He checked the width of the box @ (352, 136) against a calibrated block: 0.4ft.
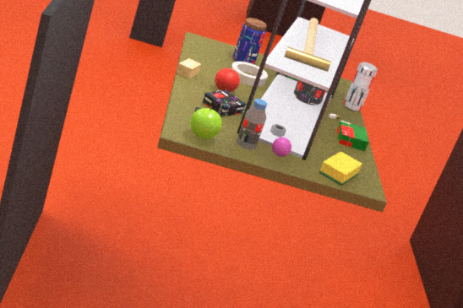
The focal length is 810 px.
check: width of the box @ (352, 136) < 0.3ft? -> No.
